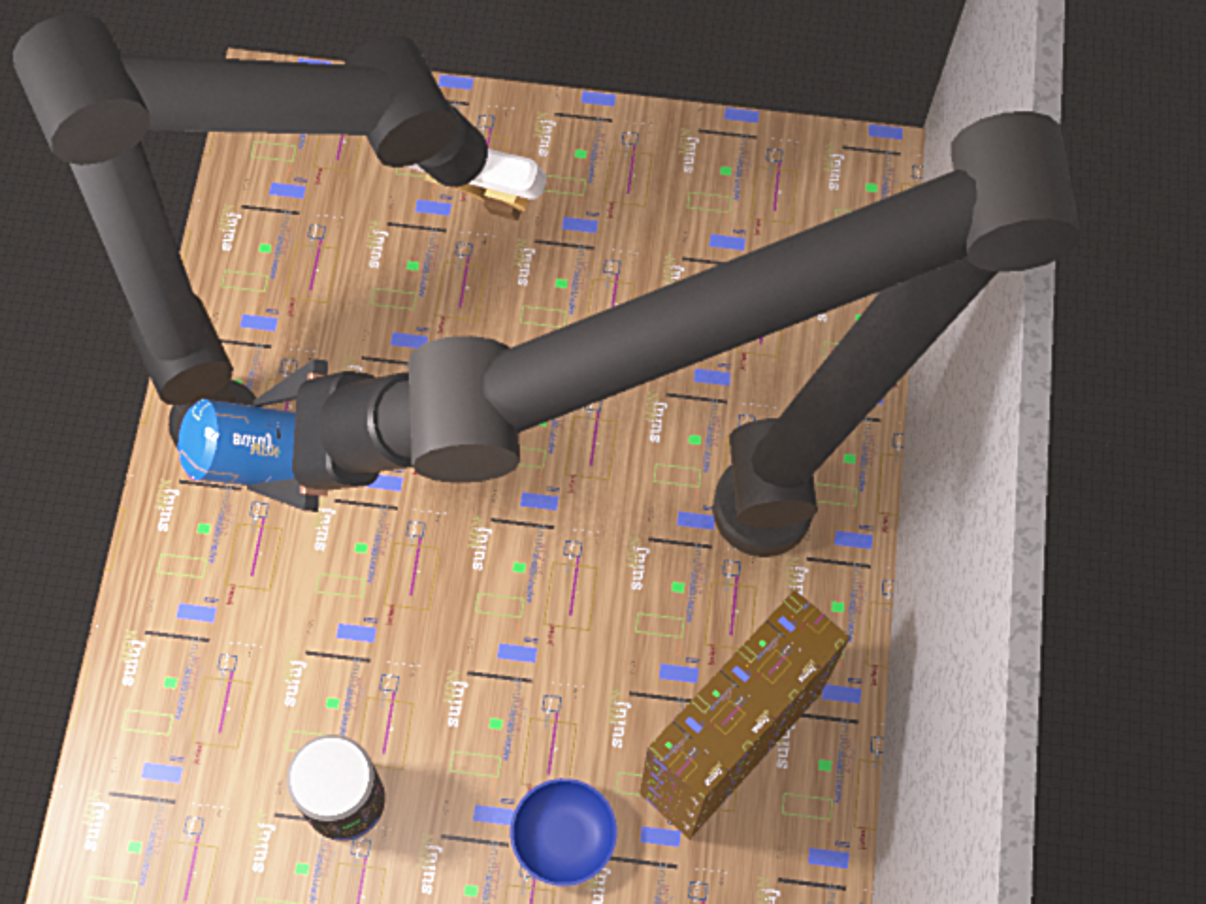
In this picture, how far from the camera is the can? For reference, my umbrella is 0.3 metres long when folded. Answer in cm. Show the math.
Real size ~ 7.0 cm
Endpoints: (298, 807), (373, 769)
Apparent size = sqrt((373 - 298)**2 + (807 - 769)**2) = 84 px
Focal length ~ 1820 px
Distance = focal length * real size / apparent size = 1820 * 7.0 / 84 = 151.7 cm
